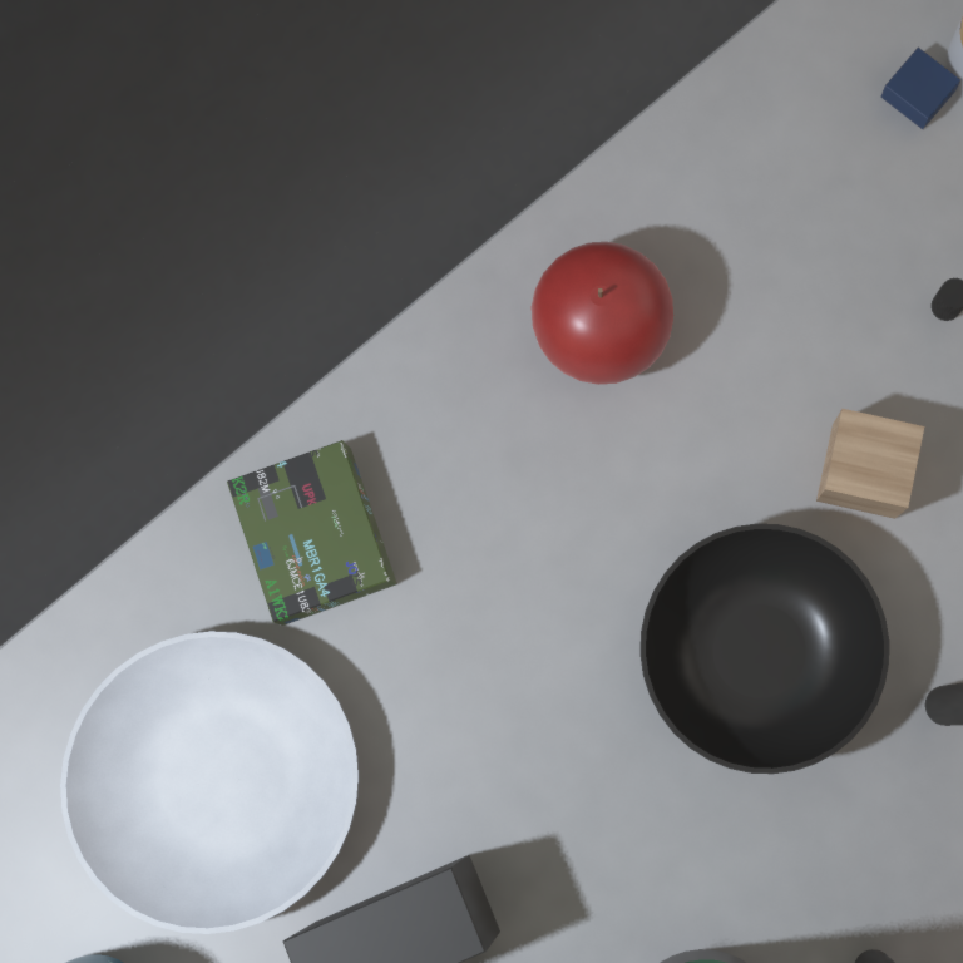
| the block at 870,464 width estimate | 4.9 centimeters |
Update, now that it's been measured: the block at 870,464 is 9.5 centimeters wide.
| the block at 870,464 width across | 9.5 centimeters |
